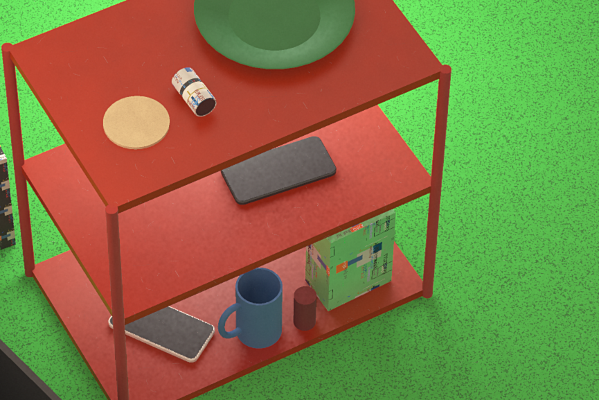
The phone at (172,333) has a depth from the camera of 4.1 metres.
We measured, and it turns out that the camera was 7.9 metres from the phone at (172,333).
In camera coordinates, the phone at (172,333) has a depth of 7.9 metres.
